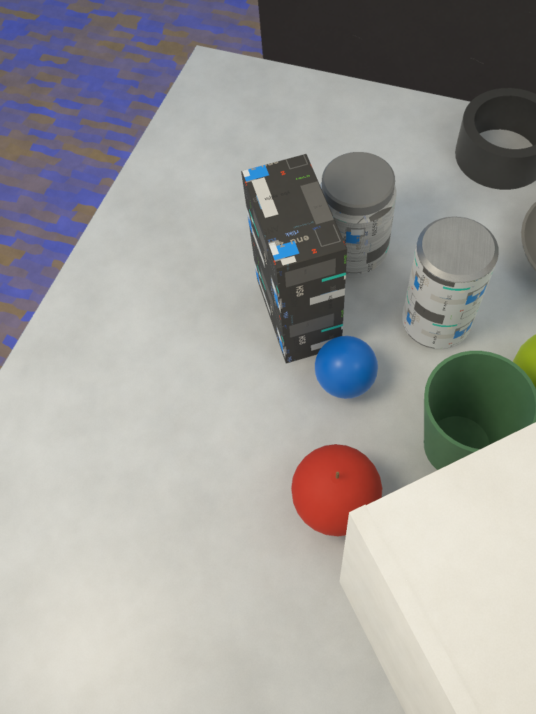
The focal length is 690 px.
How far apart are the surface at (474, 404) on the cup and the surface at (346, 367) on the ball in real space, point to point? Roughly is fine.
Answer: 12 centimetres
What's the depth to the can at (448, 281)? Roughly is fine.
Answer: 55 centimetres
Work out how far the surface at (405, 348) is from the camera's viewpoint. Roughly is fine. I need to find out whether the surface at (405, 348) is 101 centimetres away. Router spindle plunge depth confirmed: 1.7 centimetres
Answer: 66 centimetres
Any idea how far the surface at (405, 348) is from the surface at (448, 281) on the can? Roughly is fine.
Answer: 12 centimetres
